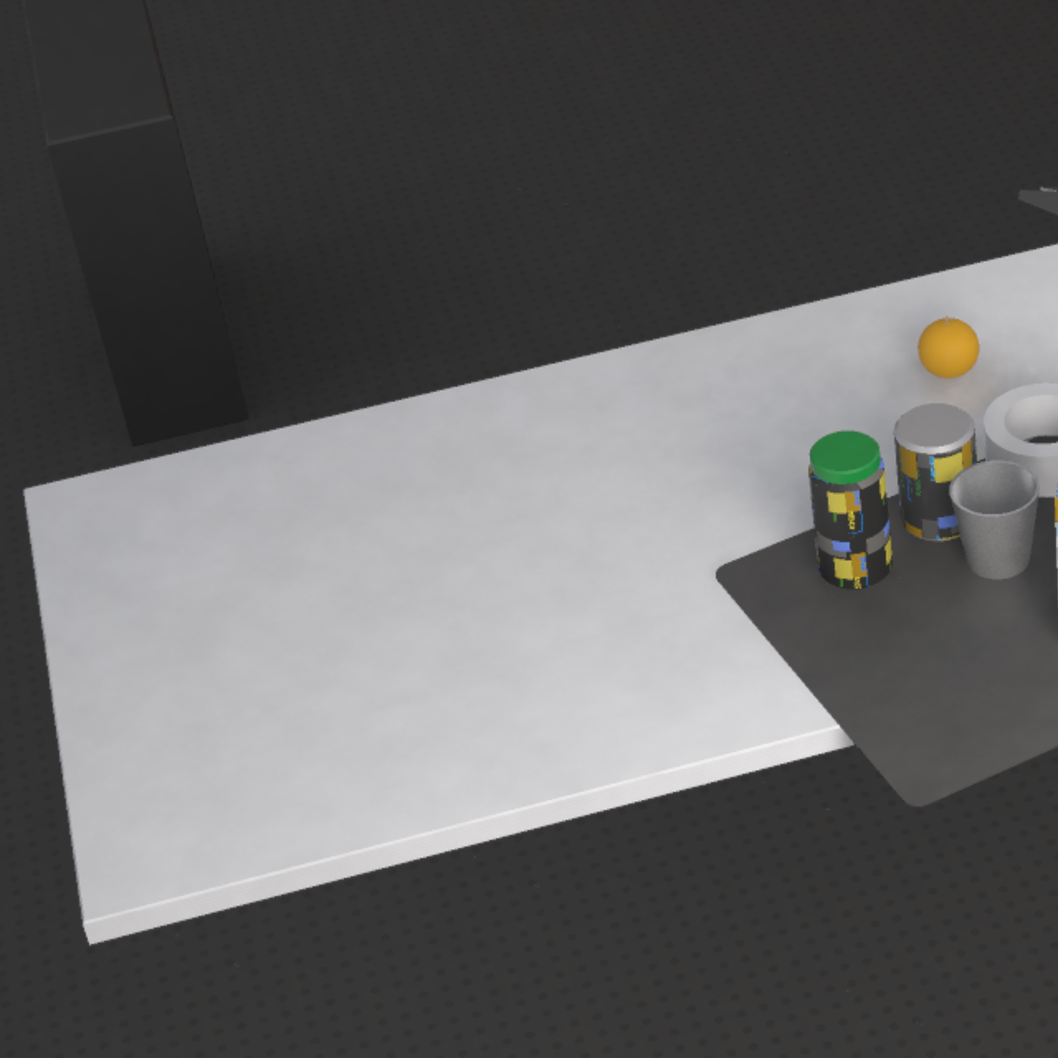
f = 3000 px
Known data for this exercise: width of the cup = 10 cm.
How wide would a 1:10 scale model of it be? 1 cm.
